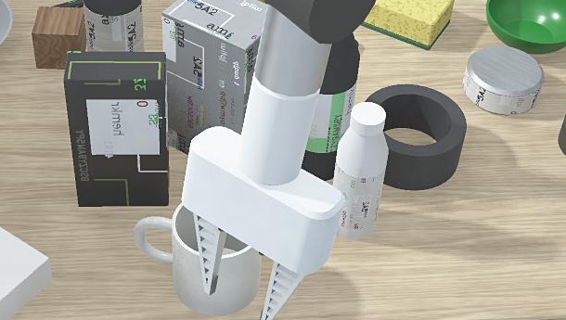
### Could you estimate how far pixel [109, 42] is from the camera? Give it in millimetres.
1063

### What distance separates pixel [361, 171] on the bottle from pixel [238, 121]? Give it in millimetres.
132

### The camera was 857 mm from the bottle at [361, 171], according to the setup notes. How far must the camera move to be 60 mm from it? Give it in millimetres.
797

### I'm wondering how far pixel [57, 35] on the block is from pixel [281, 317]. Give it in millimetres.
384

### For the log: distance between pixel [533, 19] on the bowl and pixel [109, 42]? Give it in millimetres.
484

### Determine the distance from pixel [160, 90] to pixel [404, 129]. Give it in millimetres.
294

